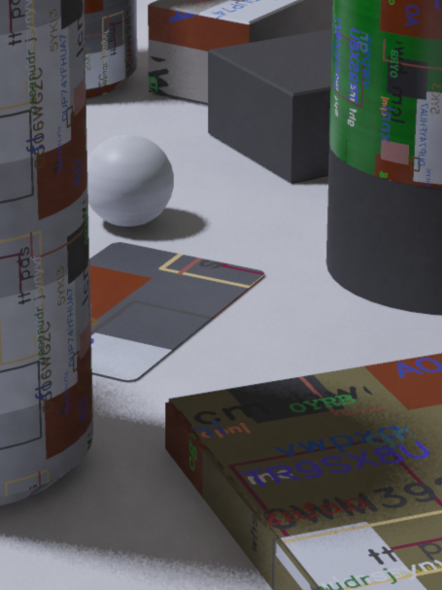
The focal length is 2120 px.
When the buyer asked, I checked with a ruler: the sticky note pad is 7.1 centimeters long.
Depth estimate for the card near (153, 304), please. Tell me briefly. Depth: 63 centimeters.
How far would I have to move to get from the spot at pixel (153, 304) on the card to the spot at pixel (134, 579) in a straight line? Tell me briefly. It comes to 15.3 centimeters.
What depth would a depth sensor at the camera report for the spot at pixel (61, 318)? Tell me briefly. Around 50.7 centimeters.
